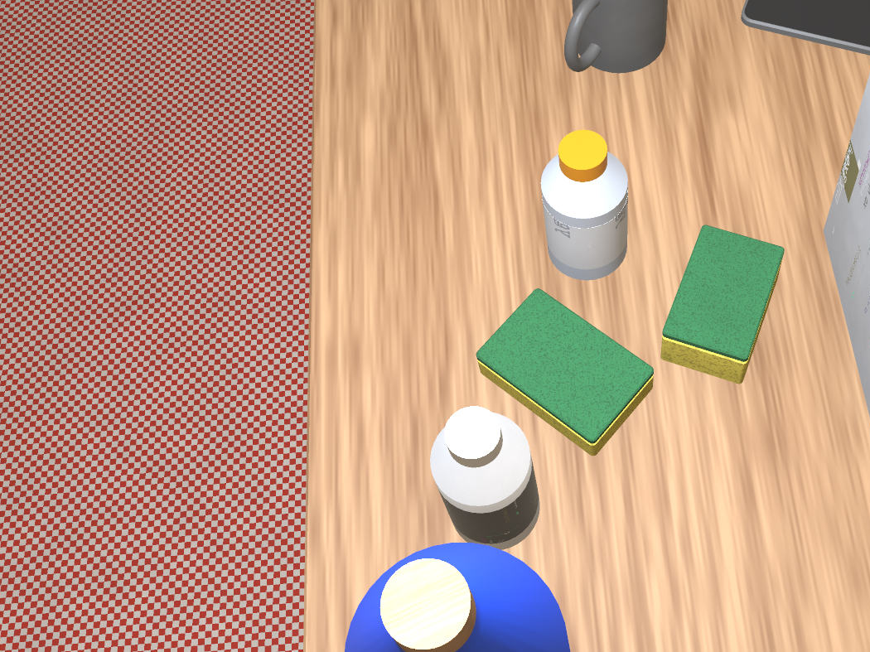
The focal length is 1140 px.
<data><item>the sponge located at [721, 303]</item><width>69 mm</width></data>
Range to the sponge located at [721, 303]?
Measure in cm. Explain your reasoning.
Actual size = 6.9 cm, as given
Edge pixels: (679, 288), (764, 317)
Apparent size = sqrt((764 - 679)**2 + (317 - 288)**2) = 90 px
Distance = focal length * actual size / apparent size = 1140 * 6.9 / 90 = 87.4 cm
